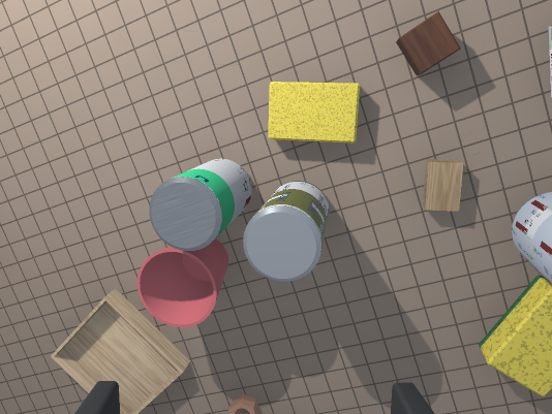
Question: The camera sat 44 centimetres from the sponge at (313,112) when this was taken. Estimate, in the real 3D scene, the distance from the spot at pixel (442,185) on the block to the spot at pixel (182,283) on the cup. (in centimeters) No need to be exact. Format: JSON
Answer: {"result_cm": 30}

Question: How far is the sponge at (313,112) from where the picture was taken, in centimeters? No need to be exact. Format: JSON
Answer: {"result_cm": 44}

